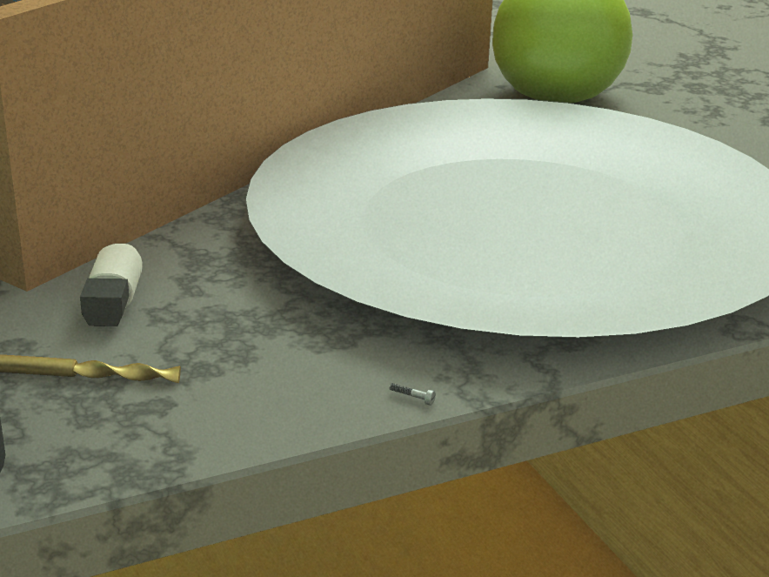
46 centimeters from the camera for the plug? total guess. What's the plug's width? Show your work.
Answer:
Depth ~ 54.9 cm
Edge pixels: (90, 276), (132, 296)
Size in pixels = sqrt((132 - 90)**2 + (296 - 276)**2) = 47 px
Focal length ~ 1310 px
Physical size = depth * size in pixels / focal length = 54.9 * 47 / 1310 = 2.0 cm
